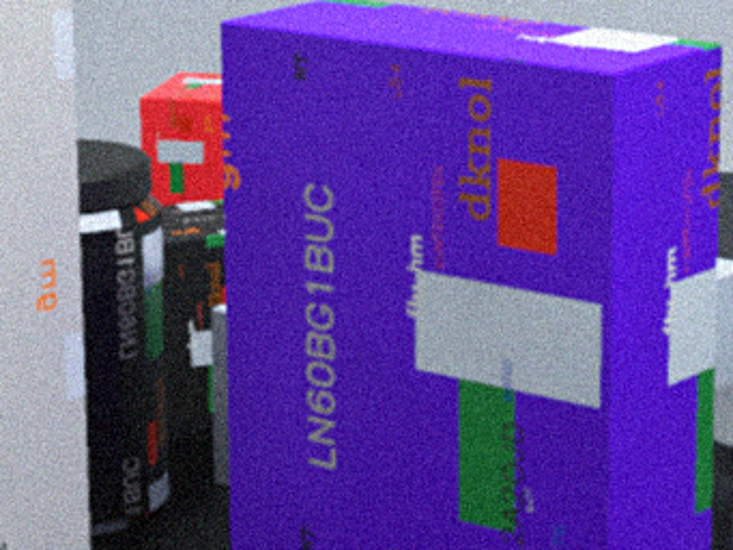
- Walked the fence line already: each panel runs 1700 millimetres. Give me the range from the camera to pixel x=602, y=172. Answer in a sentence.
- Relative to the camera, pixel x=602, y=172 sits at a depth of 961 millimetres.
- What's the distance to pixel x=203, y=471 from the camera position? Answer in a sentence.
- The depth at pixel x=203, y=471 is 1247 millimetres.
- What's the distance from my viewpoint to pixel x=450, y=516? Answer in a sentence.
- Pixel x=450, y=516 has a depth from the camera of 1029 millimetres.
